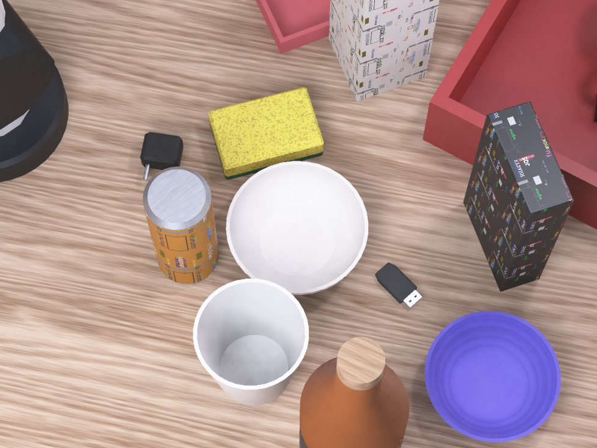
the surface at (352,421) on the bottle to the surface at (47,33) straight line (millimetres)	543
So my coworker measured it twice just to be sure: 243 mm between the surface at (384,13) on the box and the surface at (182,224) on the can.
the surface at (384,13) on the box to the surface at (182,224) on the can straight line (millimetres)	243
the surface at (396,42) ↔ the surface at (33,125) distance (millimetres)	327
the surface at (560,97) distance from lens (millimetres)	1368
